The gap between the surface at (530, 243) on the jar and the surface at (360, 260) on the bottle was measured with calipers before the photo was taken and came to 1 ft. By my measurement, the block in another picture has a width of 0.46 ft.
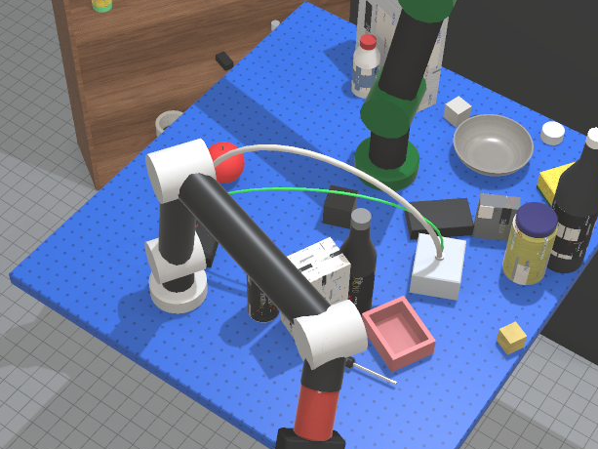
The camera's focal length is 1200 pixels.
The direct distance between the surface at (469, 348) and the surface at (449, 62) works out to 3 ft.
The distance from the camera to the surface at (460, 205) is 7 ft.
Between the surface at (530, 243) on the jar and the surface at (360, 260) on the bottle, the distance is 1 ft.
